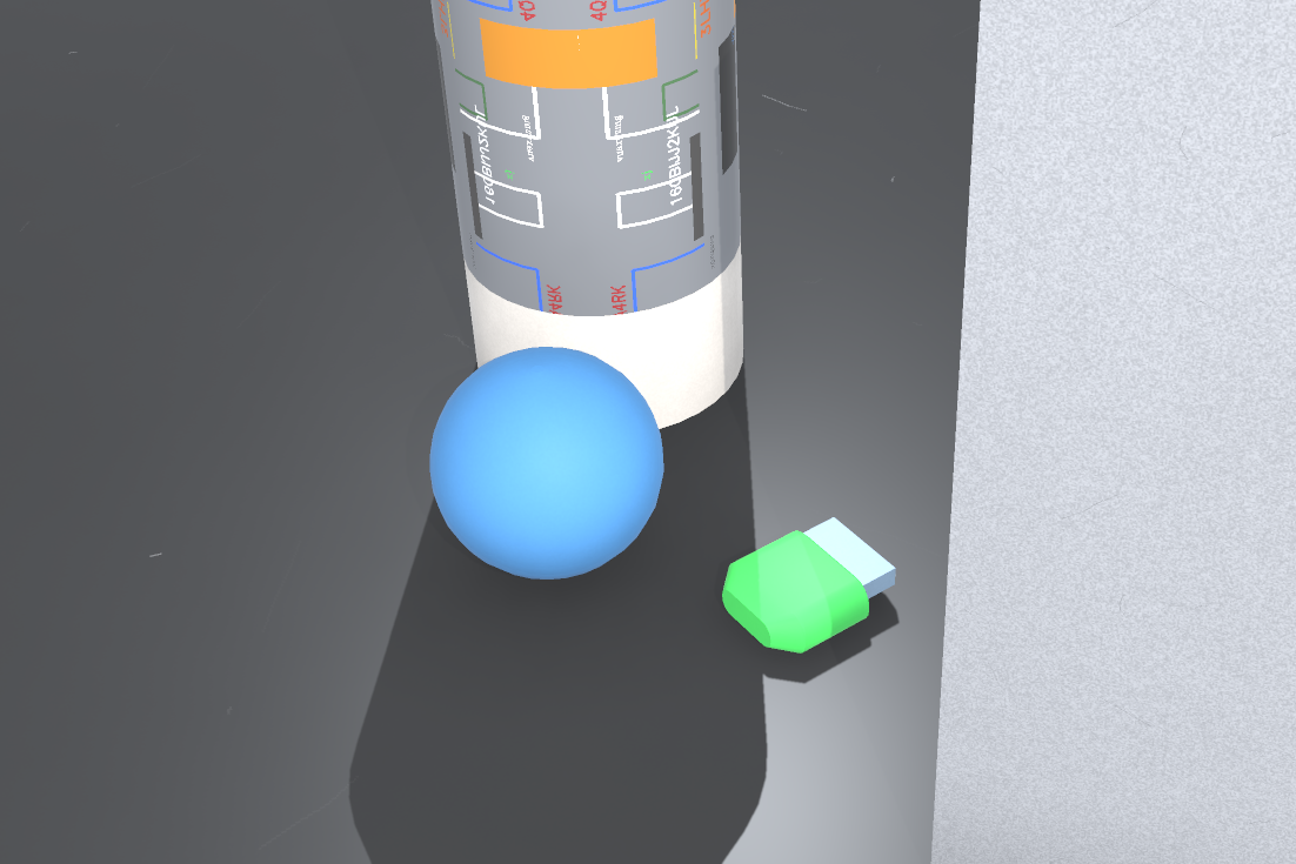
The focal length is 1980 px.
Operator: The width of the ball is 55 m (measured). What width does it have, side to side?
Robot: About 55 mm, going by the photo. Is 55 m a typo?
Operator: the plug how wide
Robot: 38 mm
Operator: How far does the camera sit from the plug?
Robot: 470 mm
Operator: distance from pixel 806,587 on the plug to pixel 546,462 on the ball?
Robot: 69 mm
